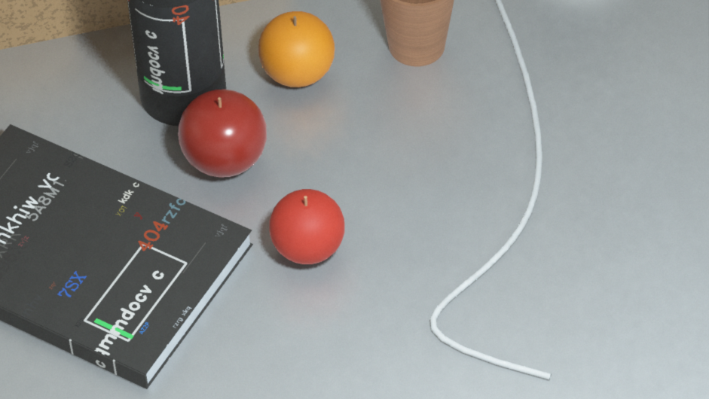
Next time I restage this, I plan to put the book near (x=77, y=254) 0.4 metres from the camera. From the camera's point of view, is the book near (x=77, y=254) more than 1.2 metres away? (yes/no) Yes.
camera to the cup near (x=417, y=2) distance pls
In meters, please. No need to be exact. Approximately 2.1 metres.
